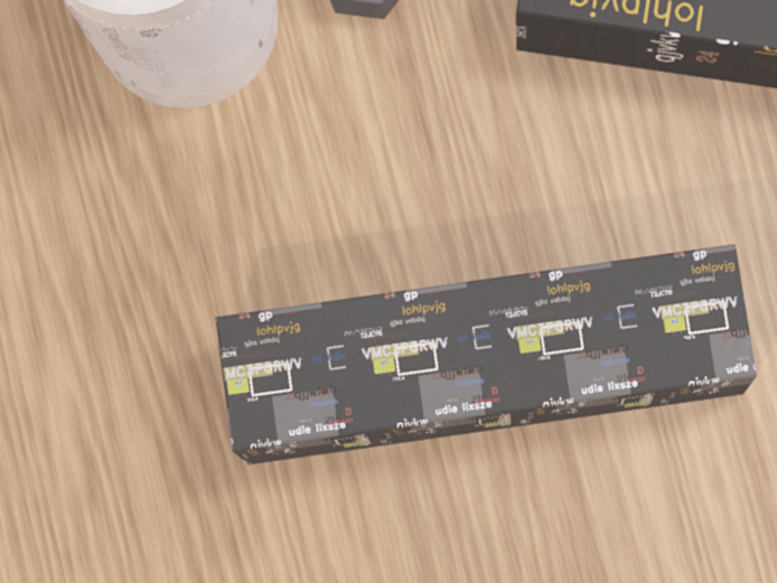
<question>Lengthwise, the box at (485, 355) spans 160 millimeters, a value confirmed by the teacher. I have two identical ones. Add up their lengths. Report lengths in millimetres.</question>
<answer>320</answer>
